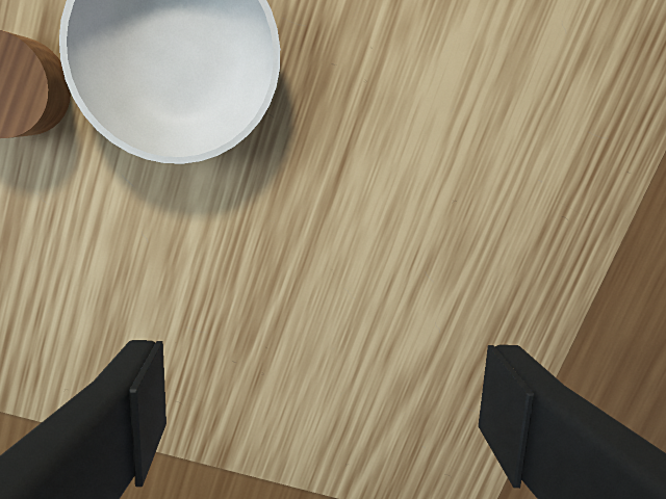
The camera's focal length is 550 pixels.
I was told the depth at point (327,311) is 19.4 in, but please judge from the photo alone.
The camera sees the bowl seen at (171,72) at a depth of 10.2 in.
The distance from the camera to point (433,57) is 10.8 in.
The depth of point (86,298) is 11.2 in.
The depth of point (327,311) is 11.8 in.
